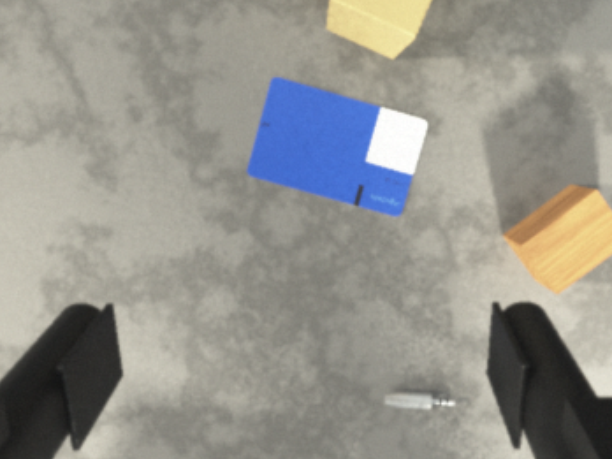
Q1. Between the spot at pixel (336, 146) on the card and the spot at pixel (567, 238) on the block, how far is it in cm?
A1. 12.7 cm

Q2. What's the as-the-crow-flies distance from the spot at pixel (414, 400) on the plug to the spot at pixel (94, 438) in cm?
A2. 17.8 cm

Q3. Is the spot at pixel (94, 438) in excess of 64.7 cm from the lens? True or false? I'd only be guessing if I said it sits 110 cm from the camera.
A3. false

